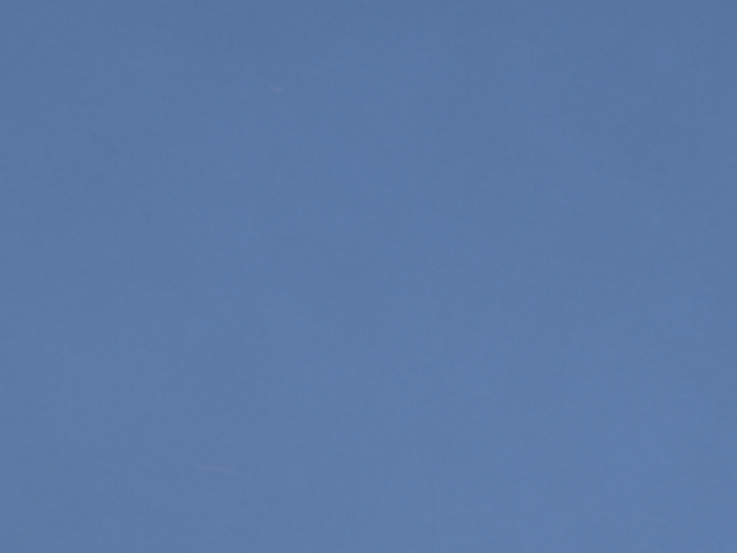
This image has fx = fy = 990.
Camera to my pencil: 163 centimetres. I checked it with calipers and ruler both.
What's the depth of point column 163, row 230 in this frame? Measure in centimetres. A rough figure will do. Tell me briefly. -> 25 centimetres or so.
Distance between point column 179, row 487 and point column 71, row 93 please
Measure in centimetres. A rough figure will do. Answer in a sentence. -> They're about 11 centimetres apart.
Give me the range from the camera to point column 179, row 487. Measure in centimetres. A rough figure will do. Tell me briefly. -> About 22 centimetres from the camera.
